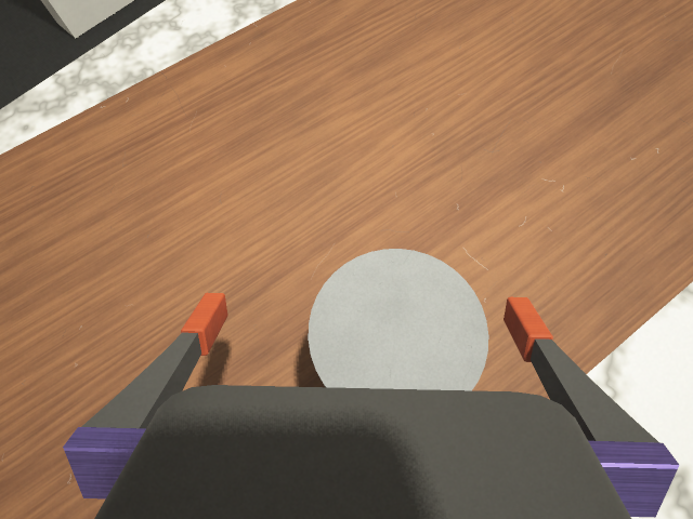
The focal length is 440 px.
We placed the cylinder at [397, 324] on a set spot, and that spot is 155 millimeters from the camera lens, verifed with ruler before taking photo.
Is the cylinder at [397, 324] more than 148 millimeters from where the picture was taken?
Yep.

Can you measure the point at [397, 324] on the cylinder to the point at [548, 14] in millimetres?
It comes to 249 millimeters.

